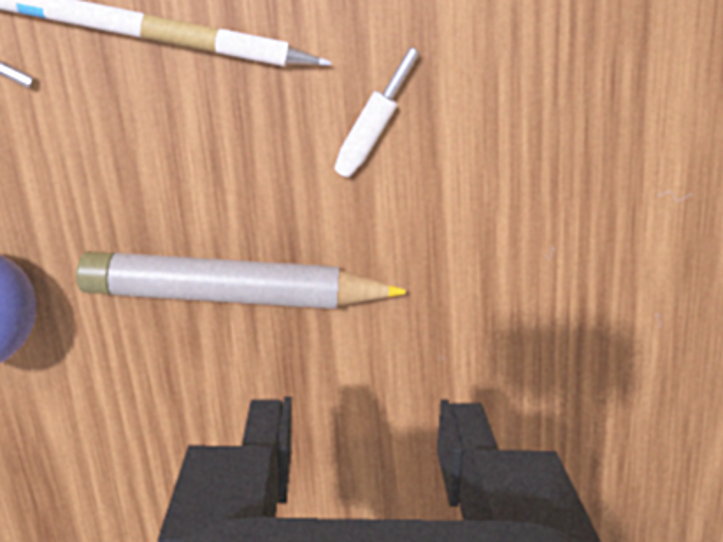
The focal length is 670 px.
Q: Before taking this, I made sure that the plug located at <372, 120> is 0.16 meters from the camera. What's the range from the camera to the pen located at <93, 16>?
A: 0.15 meters.
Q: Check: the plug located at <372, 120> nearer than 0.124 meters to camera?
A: No.
